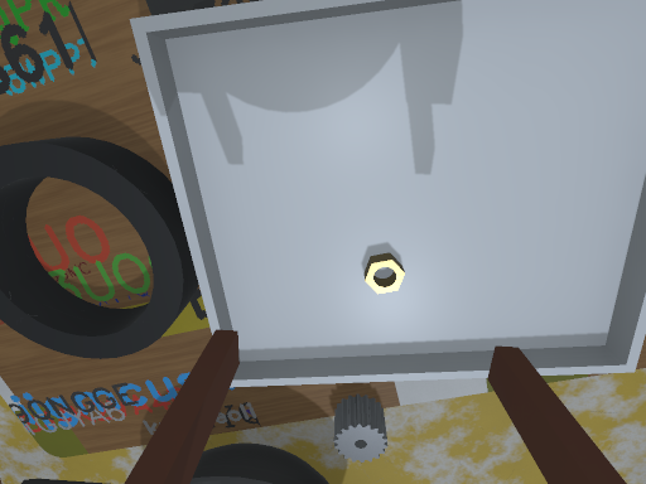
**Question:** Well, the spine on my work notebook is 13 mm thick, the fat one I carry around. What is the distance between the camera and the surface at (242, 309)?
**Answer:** 179 mm

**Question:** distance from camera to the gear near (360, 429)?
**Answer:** 182 mm

